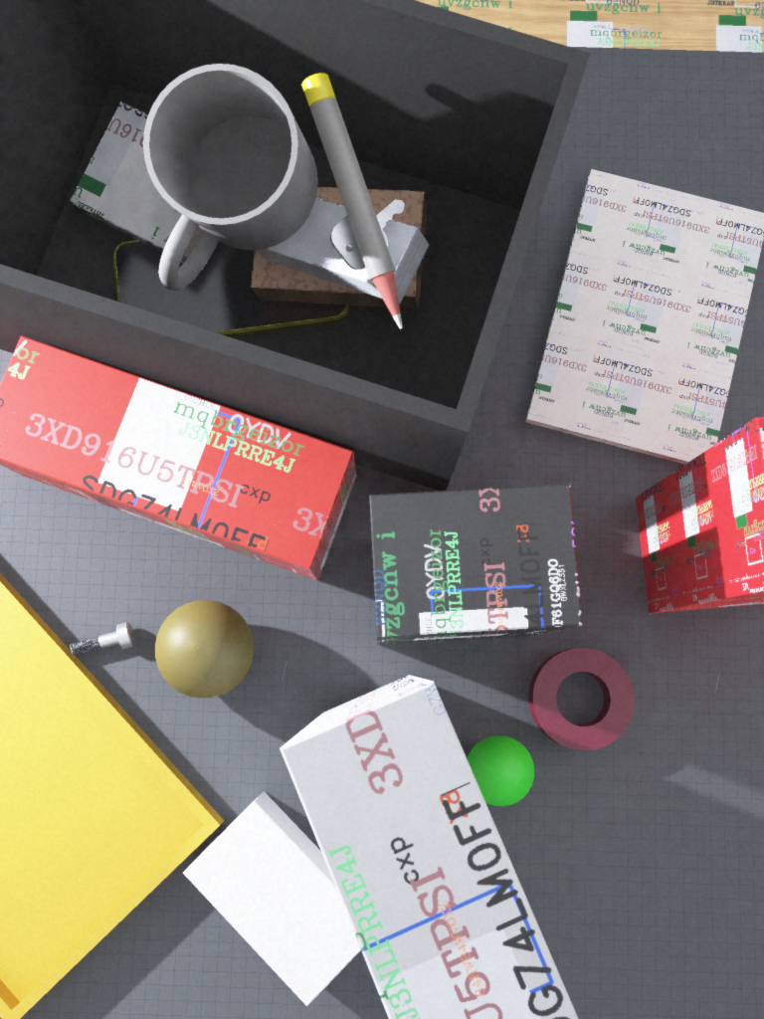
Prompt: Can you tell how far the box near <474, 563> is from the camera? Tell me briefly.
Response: About 48.1 cm from the camera.

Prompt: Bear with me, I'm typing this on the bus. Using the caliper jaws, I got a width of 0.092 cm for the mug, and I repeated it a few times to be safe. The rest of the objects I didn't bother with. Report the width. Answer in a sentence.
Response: It looks closer to 7.5 cm, so I'd double-check that 0.092 cm.

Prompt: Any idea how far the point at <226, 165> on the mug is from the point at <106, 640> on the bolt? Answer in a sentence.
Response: It's about 28.6 cm.

